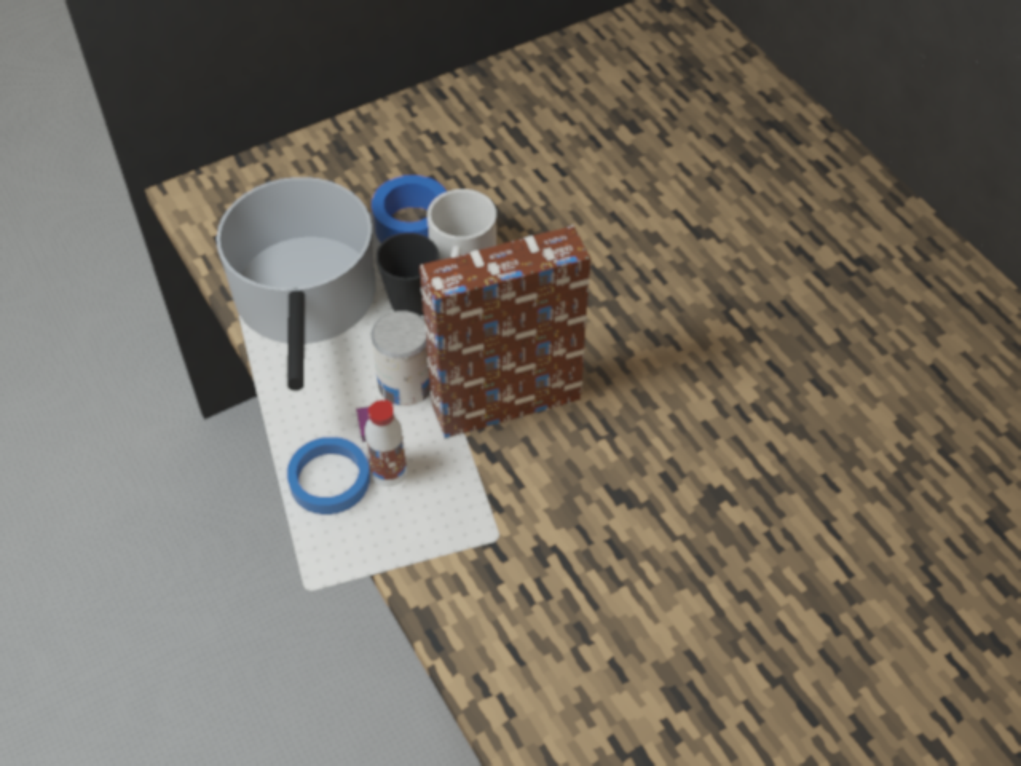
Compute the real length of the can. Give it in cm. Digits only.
12
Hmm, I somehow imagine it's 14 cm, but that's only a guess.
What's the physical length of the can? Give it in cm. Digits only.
12
